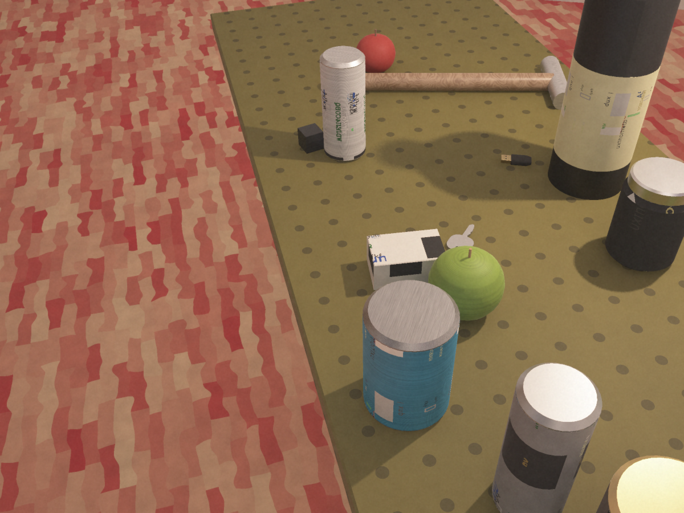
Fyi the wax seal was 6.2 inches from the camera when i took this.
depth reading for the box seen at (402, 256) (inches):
26.5
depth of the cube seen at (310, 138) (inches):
34
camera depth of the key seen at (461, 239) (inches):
29
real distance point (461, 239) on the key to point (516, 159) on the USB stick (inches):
6.6
